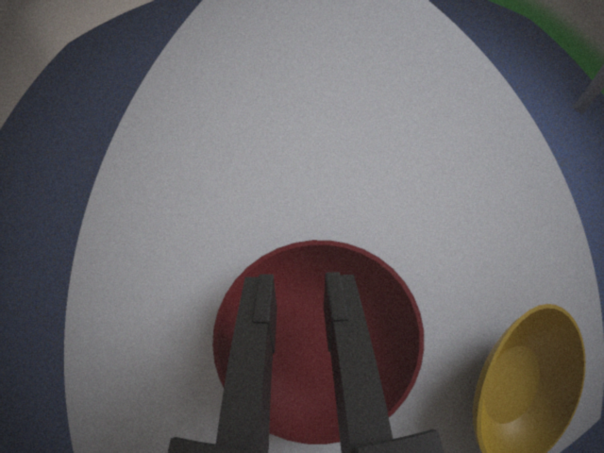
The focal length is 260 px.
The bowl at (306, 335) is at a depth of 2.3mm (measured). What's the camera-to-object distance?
About 146mm, going by the photo. Is 2.3mm a typo?
